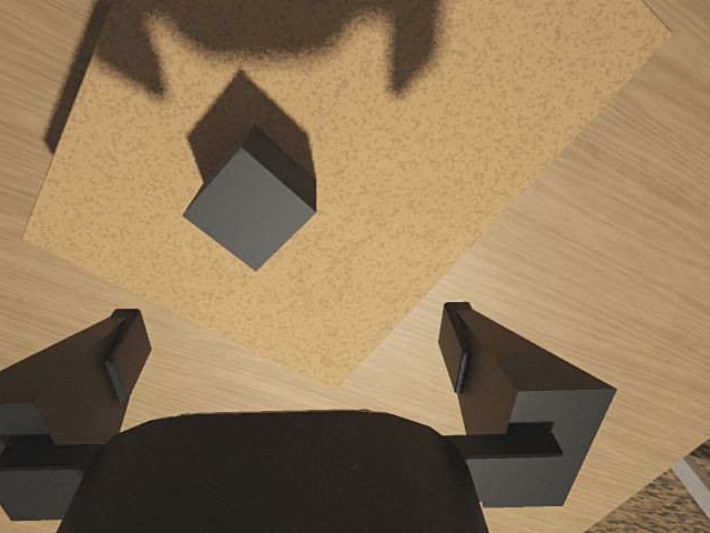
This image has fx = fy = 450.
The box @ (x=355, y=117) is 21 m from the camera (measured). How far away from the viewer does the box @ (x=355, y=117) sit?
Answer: Roughly 20.9 centimeters. The 21 m figure must have the wrong number or unit.
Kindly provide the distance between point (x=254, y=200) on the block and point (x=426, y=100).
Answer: 9.2 centimeters
